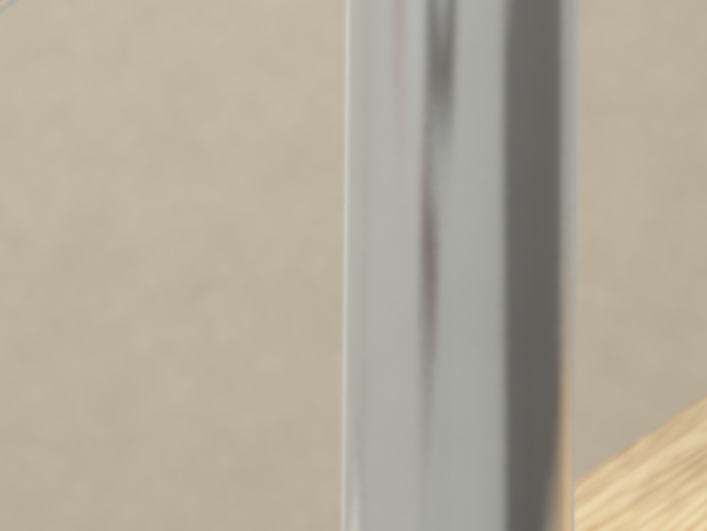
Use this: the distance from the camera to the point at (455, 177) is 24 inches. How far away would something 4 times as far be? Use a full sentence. That would be 96 inches.
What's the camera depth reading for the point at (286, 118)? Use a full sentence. The point at (286, 118) sits 90.3 inches from the camera.
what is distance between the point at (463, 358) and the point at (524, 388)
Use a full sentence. In the real scene, the point at (463, 358) and the point at (524, 388) are separated by 0.6 inches, point to point.
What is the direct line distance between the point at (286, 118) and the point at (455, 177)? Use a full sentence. Going straight from the point at (286, 118) to the point at (455, 177) covers 66.6 inches.
